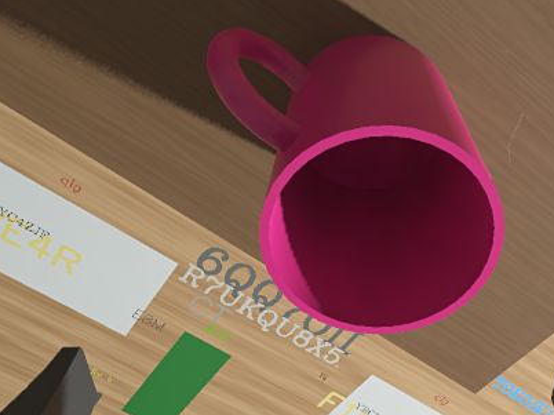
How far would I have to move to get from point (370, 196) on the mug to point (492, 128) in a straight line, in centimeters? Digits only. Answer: 6.4
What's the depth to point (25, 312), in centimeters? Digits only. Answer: 34.6
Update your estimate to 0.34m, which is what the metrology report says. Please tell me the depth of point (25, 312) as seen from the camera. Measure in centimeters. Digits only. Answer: 34
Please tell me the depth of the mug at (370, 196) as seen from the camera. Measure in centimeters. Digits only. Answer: 26.9
